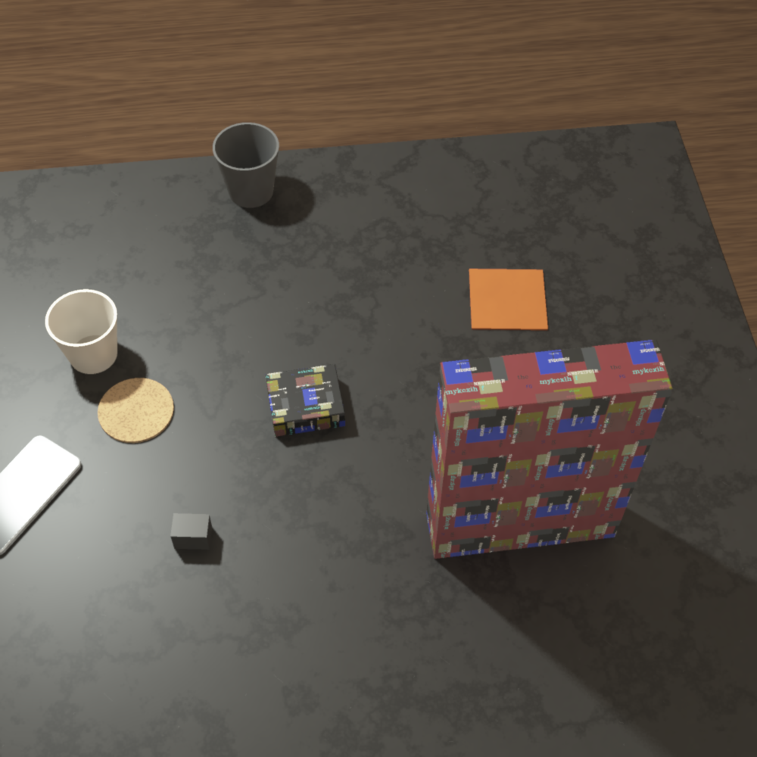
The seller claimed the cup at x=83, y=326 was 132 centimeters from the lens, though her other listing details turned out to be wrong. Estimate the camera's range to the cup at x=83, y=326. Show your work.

Real size ≈ 8.3 cm
Edge pixels: (48, 331), (116, 331)
Size in the image = 116 − 48 = 68 px
Focal length ≈ 1180 px
Distance from the camera = focal length × real size / size in the image = 1180 × 8.3 / 68 = 144.0 cm
